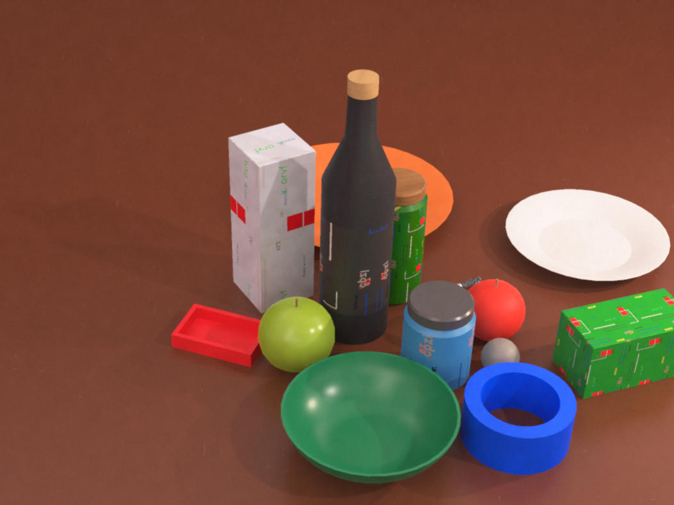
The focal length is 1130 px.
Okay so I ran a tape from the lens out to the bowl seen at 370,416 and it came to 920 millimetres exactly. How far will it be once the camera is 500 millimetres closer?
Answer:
420 millimetres.
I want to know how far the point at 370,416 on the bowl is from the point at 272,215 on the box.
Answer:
194 millimetres.
